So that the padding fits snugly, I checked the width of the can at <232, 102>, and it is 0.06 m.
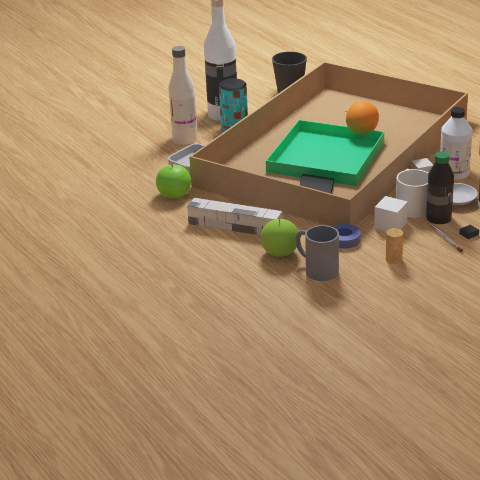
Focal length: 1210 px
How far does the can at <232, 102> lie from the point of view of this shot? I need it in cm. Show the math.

True span = 6.0 cm (your figure)
Edge pixels: (219, 105), (247, 104)
Span in the image = sqrt((247 - 219)^2 + (105 - 104)^2) = 28 px
Depth = focal length * true span / span in the image = 1210 * 6.0 / 28 = 259.3 cm
